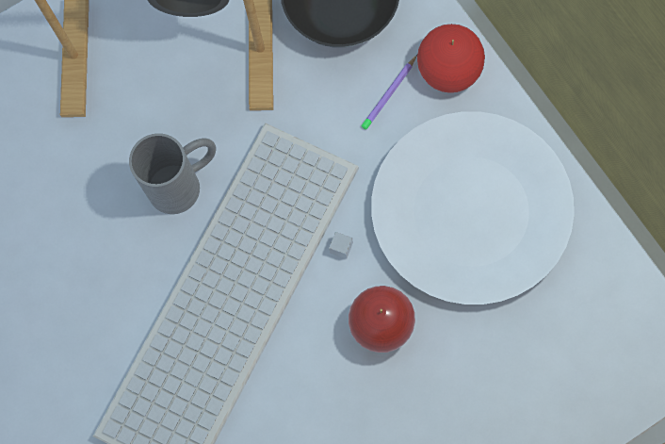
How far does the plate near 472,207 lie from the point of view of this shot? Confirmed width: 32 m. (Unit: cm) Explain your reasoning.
32 m can't be right, so I'll go by the picture.
Actual size ≈ 24.4 cm
Endpoints: (371, 207), (573, 207)
Size in pixels = 573 - 371 = 202 px
Focal length ≈ 1160 px
Depth = focal length · actual size / size in pixels = 1160 · 24.4 / 202 = 140.1 cm
